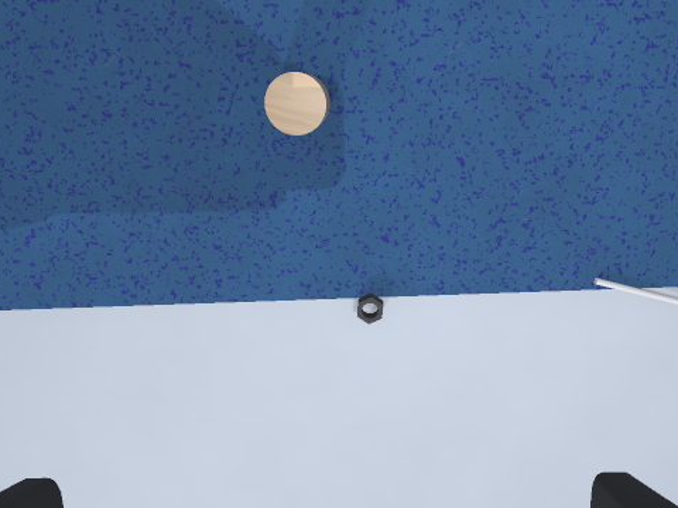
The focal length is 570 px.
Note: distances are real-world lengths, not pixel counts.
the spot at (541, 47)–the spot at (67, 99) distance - 27.6 cm.
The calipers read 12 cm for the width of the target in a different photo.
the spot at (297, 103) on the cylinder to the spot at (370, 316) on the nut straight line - 14.1 cm.
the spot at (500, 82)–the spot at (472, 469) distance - 26.7 cm.
